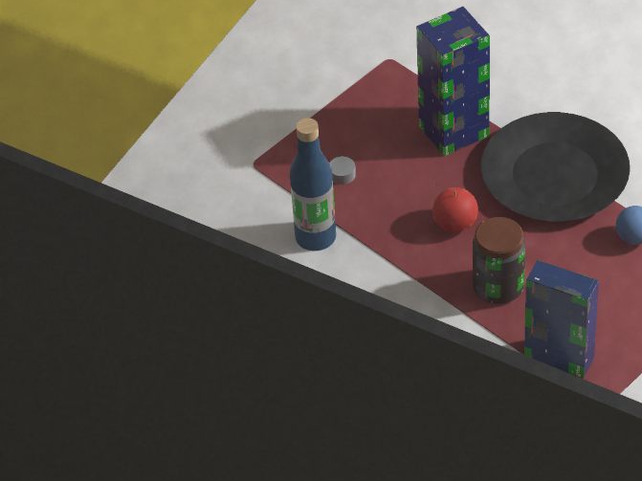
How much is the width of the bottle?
0.06 meters
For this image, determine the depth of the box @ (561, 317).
3.15 meters
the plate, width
0.22 meters
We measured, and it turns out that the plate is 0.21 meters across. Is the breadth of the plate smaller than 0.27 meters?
yep
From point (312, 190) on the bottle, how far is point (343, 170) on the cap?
0.17 meters
